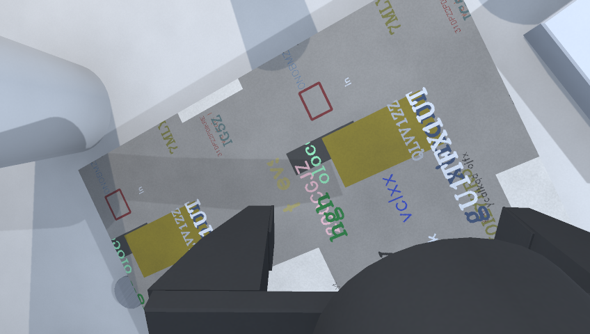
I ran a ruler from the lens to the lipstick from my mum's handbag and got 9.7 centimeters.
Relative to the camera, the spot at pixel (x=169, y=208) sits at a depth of 19.3 centimeters.
